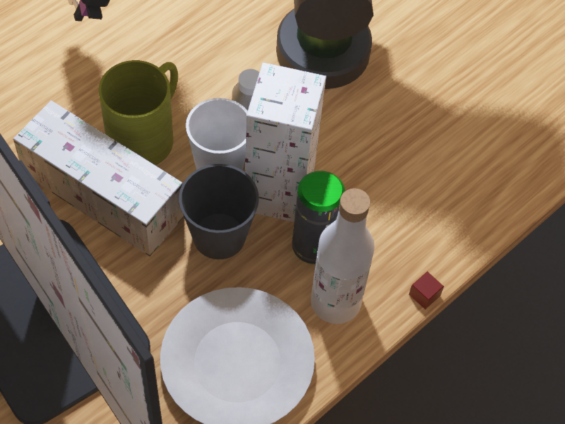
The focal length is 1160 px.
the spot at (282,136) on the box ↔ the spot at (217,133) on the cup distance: 18cm
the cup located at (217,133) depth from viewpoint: 142cm
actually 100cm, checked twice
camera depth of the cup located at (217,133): 100cm
